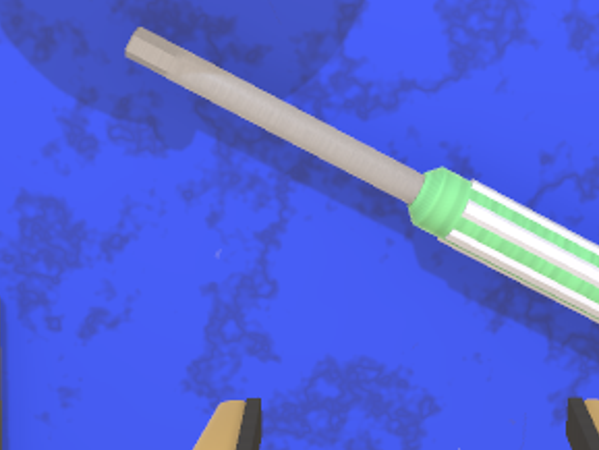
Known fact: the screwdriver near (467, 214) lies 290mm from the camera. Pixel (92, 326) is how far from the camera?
327mm.
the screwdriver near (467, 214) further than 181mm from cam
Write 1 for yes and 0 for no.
1
